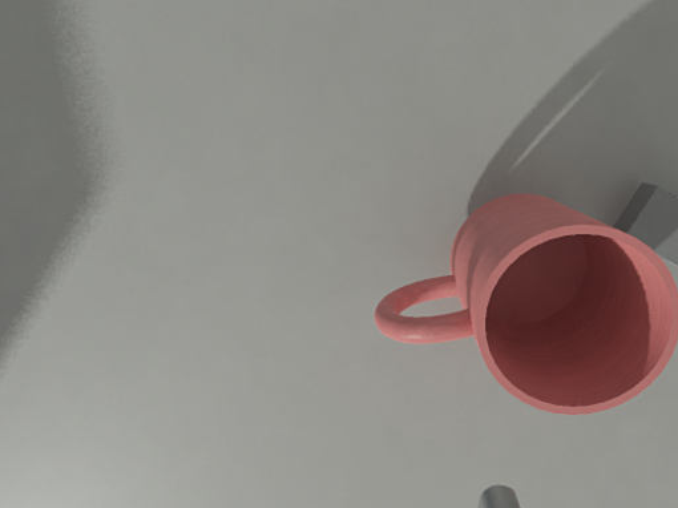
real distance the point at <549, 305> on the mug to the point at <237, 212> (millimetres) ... 159
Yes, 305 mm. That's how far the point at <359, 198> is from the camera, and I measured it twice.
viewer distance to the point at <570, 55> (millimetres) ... 285
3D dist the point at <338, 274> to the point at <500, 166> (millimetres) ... 93
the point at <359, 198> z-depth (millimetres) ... 305
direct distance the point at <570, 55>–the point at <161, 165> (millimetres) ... 199
